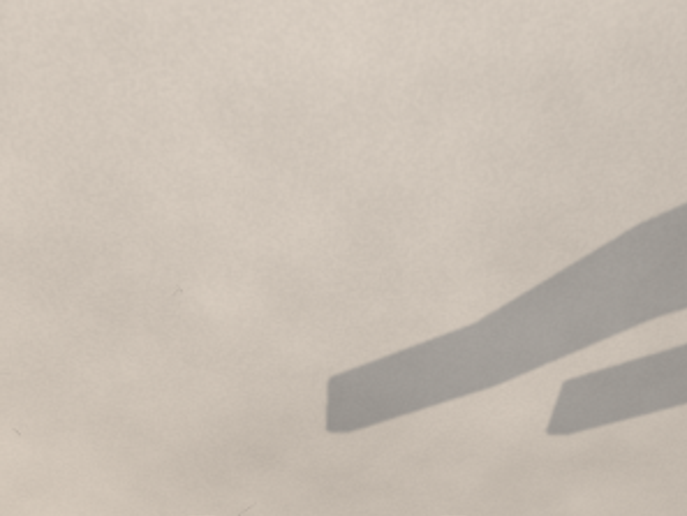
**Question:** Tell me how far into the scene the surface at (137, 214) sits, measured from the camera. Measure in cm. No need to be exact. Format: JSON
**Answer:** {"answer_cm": 12}

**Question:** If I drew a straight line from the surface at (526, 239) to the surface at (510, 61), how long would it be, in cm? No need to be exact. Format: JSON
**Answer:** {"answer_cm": 3}

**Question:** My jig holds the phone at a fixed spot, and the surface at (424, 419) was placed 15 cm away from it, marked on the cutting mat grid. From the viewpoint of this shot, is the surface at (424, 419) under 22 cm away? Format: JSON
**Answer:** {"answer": true}

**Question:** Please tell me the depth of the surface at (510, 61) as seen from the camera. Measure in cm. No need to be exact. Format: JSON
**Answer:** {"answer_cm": 11}

